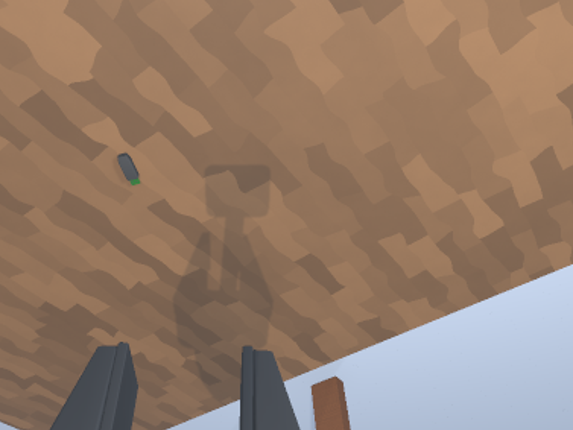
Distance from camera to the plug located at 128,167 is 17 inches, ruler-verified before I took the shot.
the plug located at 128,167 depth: 17 inches.
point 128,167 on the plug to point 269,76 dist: 5 inches.
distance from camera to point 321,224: 20 inches.
